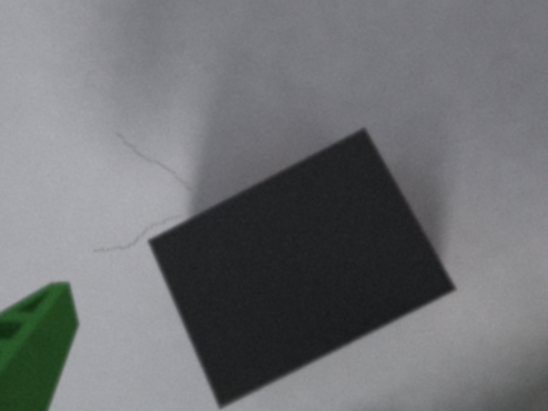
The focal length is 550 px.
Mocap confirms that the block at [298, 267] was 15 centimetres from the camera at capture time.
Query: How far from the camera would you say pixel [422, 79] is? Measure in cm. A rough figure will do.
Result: 19 centimetres
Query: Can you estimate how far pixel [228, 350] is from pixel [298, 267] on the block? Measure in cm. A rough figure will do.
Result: 3 centimetres
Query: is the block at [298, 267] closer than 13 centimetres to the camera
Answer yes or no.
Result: no
